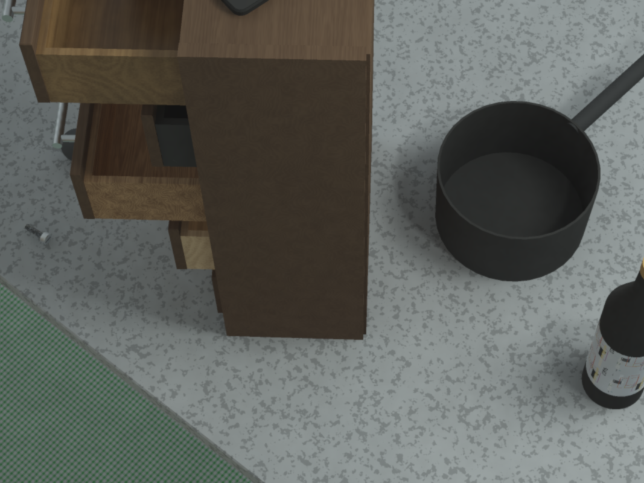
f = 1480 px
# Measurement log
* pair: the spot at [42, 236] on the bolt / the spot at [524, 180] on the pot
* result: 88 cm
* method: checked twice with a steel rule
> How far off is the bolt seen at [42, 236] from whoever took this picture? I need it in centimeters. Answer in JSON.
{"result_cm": 265}
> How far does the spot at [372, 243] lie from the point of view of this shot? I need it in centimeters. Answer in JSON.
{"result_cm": 265}
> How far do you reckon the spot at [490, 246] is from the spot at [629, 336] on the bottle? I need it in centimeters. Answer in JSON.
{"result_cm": 34}
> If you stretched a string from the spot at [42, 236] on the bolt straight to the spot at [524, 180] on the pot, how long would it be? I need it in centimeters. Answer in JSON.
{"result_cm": 88}
